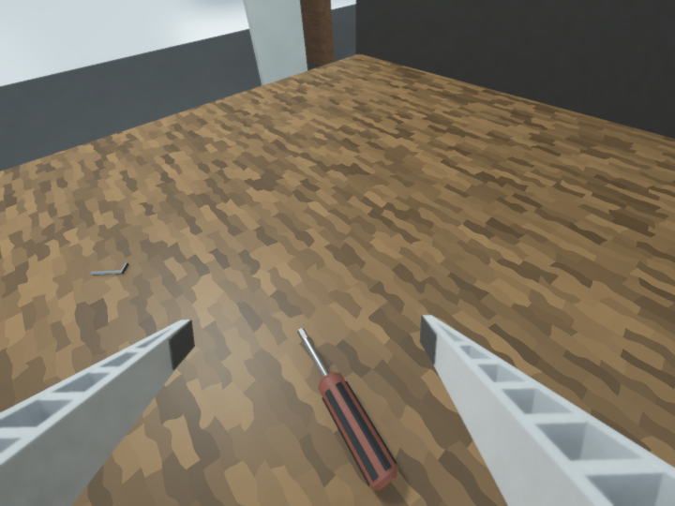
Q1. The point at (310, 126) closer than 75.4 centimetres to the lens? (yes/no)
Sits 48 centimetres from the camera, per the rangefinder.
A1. Yes

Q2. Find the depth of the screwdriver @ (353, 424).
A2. The camera is 17.6 centimetres from the screwdriver @ (353, 424).

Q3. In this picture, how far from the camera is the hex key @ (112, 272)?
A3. It's 28.7 centimetres away.

